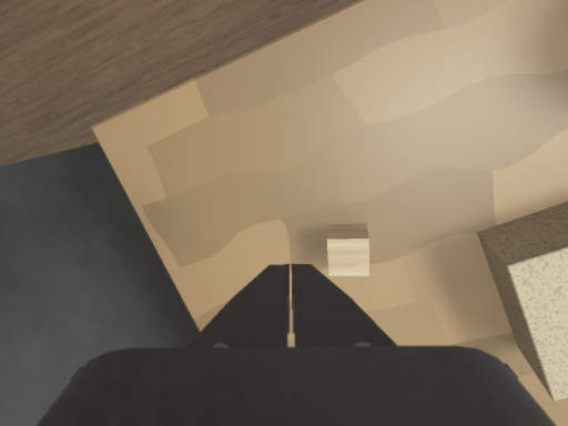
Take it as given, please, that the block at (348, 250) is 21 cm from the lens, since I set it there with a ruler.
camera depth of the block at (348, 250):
21 cm
